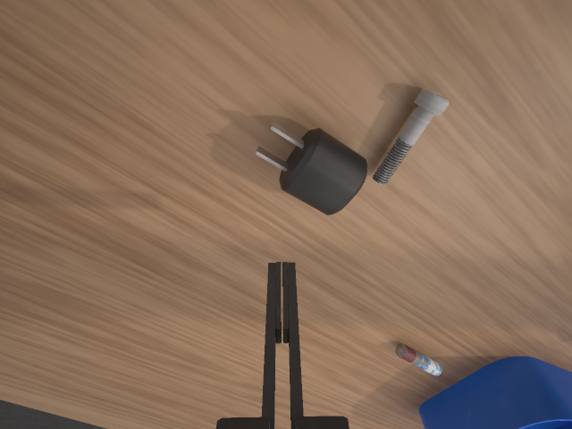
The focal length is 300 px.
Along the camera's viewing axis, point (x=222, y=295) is 8 inches out.
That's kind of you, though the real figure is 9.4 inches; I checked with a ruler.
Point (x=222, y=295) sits 9.4 inches from the camera.
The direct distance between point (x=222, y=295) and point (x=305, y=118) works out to 6 inches.
